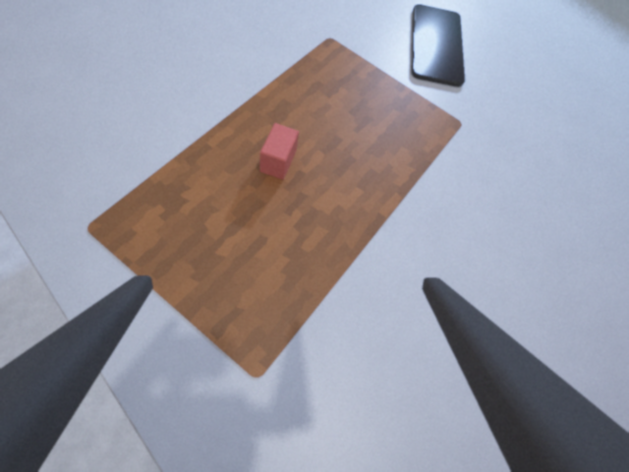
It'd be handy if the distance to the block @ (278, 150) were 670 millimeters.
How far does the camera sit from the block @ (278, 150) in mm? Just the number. 352
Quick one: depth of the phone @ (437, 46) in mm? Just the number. 491
